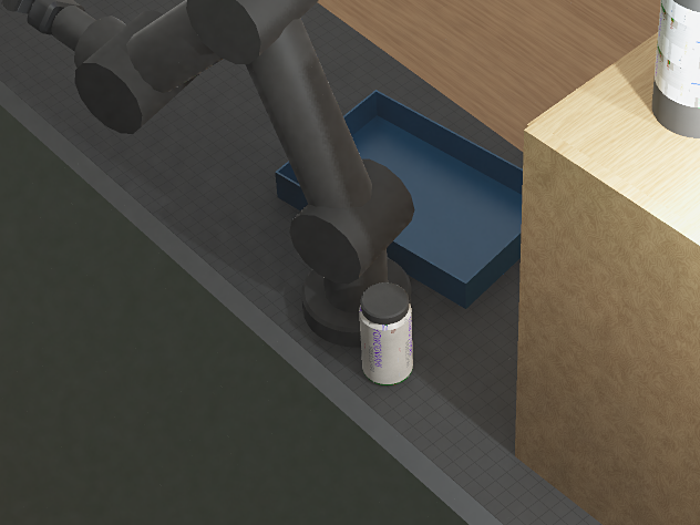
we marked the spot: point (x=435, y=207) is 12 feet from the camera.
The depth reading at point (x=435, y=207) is 12 feet.
